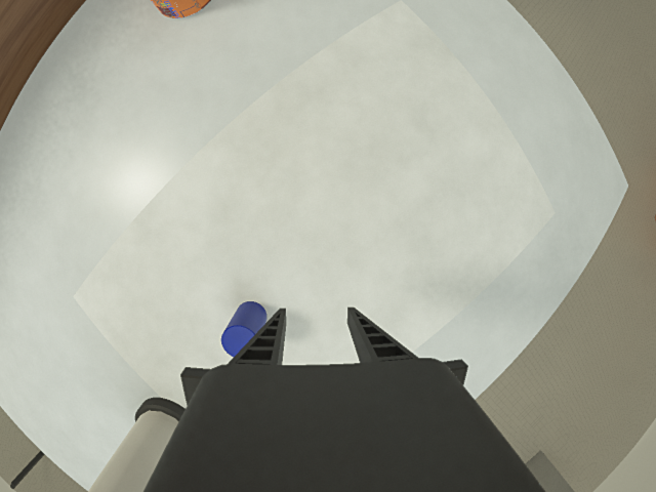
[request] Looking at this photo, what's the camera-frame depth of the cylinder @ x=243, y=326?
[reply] 24.7 cm
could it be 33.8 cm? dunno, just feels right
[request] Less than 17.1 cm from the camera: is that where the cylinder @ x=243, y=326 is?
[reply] no
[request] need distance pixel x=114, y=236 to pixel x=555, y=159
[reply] 54.5 cm
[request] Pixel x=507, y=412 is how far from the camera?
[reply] 132.5 cm
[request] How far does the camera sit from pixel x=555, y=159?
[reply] 31.1 cm
